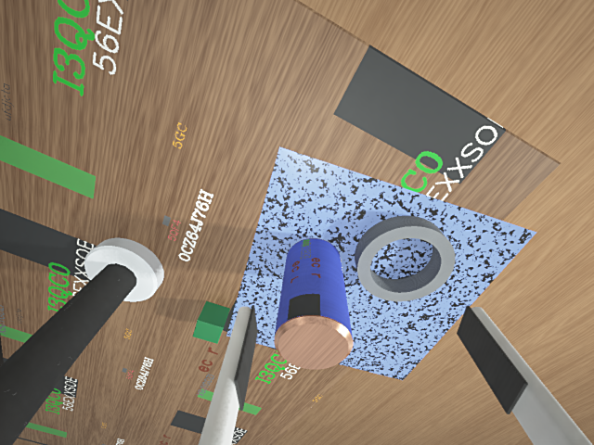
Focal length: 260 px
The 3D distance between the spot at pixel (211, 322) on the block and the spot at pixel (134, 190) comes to 18.7 cm.
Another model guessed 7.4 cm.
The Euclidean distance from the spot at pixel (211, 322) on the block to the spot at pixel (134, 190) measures 18.7 cm.
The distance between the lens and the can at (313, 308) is 21.2 cm.
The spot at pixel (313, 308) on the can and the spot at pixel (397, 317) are 20.7 cm apart.
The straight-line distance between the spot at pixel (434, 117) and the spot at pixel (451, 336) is 141.9 cm.
